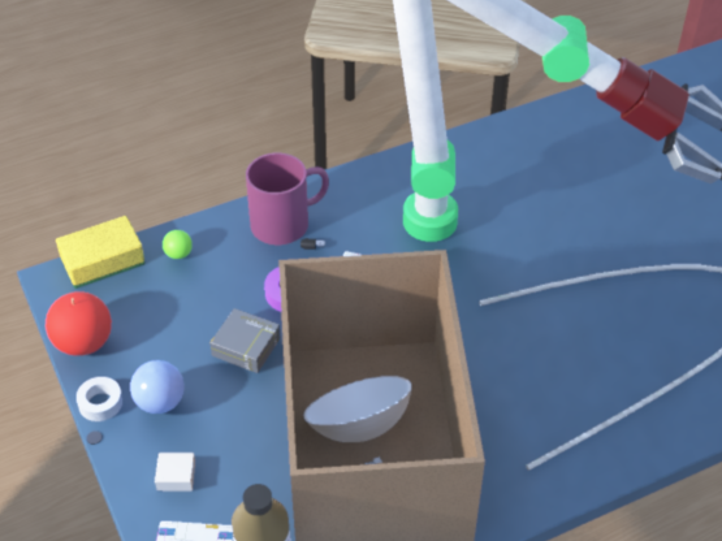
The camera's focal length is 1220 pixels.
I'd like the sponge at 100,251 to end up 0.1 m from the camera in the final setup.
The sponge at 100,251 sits 1.6 m from the camera.
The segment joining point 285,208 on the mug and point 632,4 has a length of 2 m.
